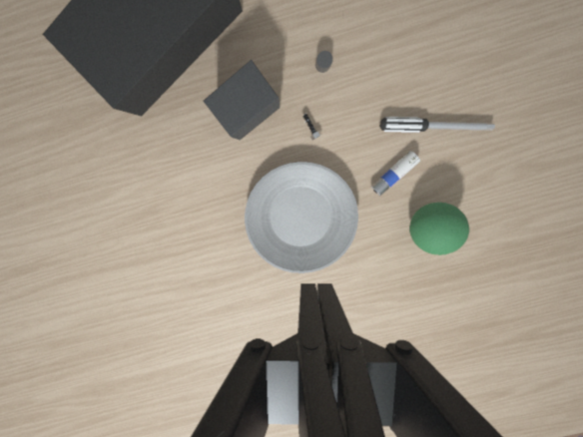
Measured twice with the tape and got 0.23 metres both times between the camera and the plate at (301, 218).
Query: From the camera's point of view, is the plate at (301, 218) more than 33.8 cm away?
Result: no
